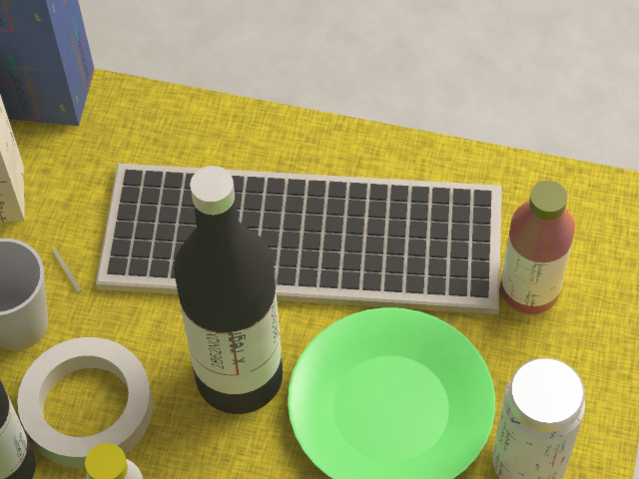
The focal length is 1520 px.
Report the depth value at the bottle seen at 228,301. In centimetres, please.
113.7 centimeters.
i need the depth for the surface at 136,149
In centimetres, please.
144.5 centimeters.
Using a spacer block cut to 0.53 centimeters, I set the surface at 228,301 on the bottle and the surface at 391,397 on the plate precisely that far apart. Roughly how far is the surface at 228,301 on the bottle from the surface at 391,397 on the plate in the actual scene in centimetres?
It looks closer to 22.8 centimeters, so I'd double-check that 0.53 centimeters.
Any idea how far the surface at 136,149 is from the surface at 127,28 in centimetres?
101.6 centimeters.
